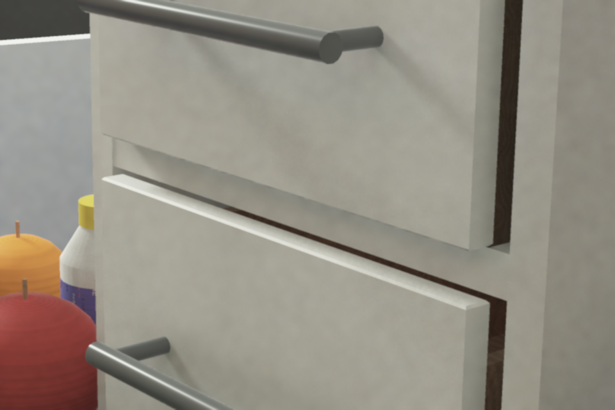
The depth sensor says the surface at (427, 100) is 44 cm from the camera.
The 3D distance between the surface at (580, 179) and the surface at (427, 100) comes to 5 cm.
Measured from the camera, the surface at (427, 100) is 44 cm away.
